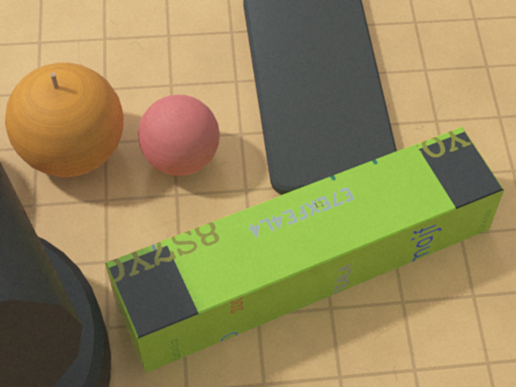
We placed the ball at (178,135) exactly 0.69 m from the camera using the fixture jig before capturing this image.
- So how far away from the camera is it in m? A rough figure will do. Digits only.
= 0.69
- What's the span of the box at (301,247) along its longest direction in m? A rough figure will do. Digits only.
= 0.25
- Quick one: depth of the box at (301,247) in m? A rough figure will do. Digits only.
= 0.65
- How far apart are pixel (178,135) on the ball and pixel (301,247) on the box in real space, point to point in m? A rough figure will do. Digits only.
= 0.12
